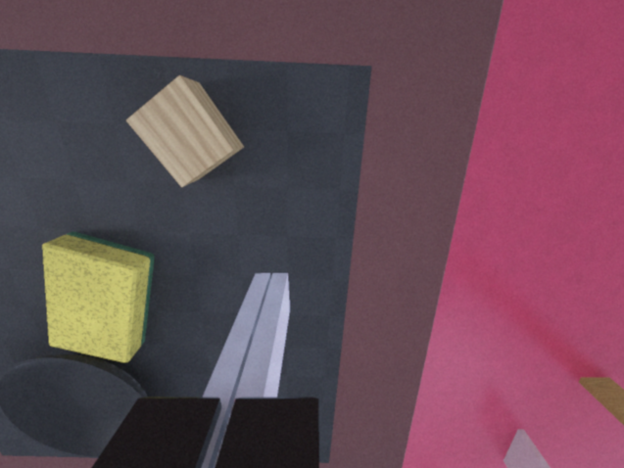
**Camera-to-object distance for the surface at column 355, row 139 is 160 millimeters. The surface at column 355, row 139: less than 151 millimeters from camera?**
No

